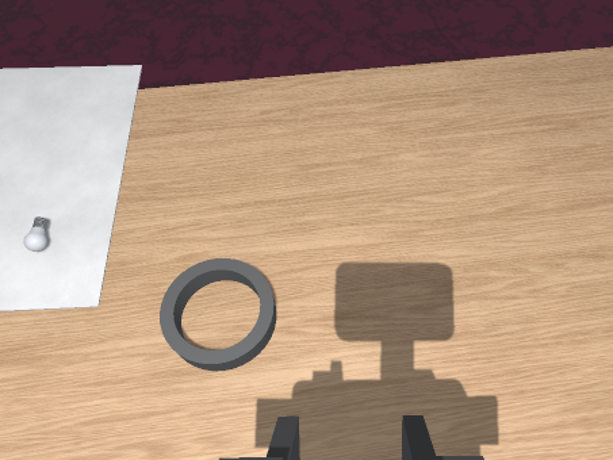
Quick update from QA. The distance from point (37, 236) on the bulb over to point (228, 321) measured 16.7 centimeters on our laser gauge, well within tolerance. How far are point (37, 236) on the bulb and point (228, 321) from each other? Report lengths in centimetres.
16.7 centimeters
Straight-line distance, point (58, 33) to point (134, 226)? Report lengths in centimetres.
158.3 centimeters
